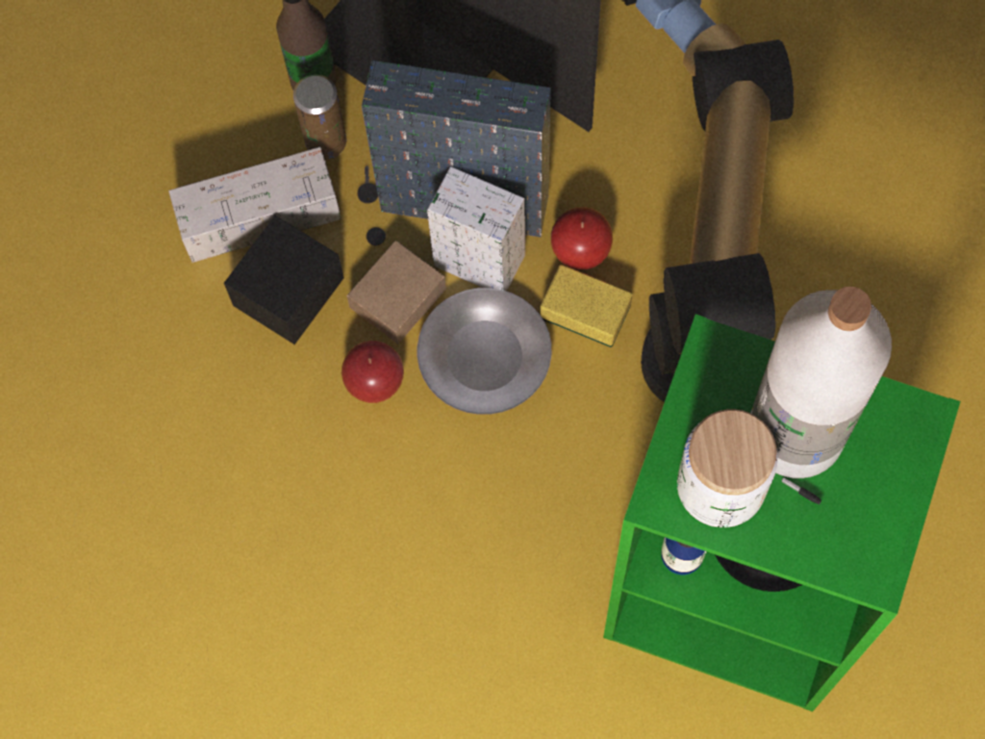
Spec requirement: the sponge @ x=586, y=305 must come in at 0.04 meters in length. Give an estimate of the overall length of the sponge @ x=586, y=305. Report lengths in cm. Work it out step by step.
Distance ≈ 226.4 cm
Edge pixels: (548, 290), (623, 321)
Span in pixels = sqrt((623 - 548)^2 + (321 - 290)^2) = 81 px
Focal length ≈ 1870 px
Physical span = distance * span in pixels / focal length = 226.4 * 81 / 1870 = 9.8 cm
